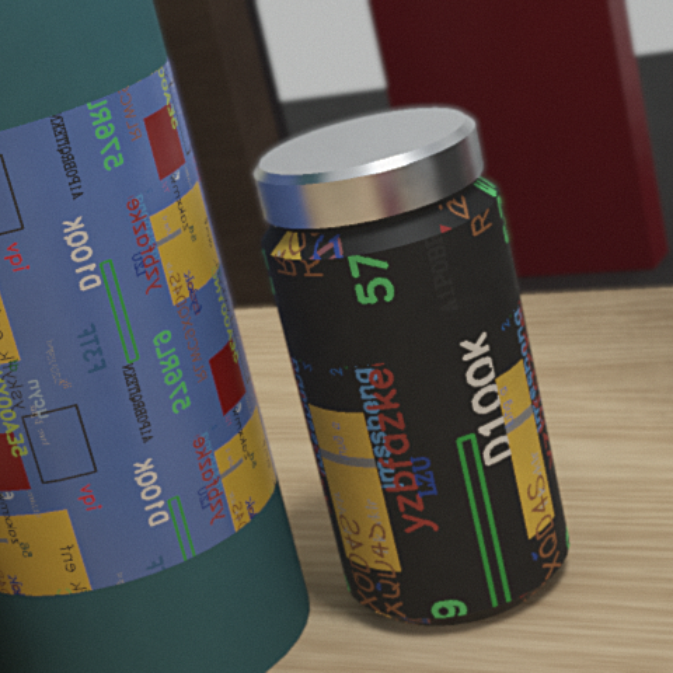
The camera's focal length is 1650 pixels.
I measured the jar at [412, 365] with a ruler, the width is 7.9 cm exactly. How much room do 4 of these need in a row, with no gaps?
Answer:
Going by the figure you gave, it's 31.6 cm.
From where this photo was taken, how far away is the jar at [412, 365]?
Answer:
The depth is 52.7 cm.
